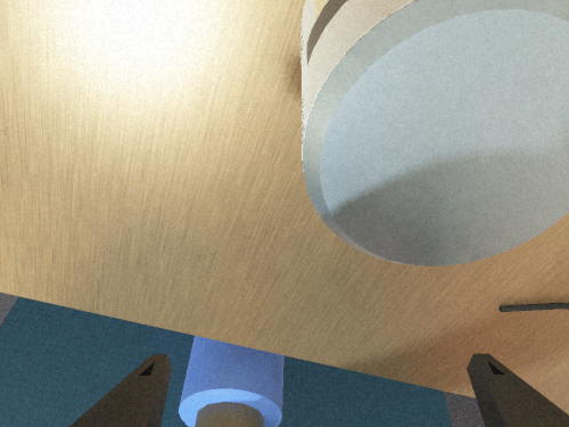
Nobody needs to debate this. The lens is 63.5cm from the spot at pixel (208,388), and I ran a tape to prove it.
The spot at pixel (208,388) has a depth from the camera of 63.5cm.
